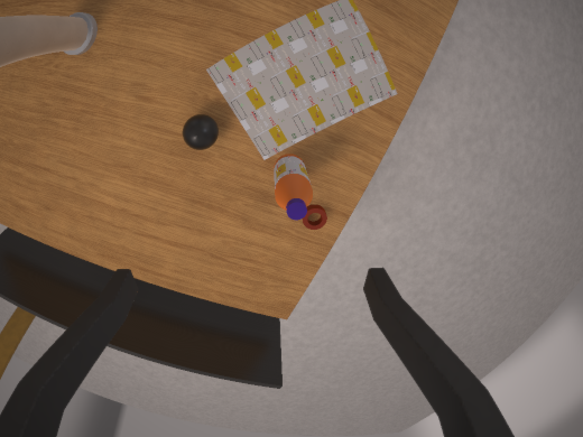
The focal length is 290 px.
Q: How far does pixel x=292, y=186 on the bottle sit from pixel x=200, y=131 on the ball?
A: 184 mm
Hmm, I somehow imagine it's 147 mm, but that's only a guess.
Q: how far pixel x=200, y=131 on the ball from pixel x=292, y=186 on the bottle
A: 184 mm
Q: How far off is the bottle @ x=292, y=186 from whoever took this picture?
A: 438 mm
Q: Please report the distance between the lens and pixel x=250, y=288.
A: 729 mm
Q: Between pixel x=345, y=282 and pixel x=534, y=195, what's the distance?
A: 1720 mm
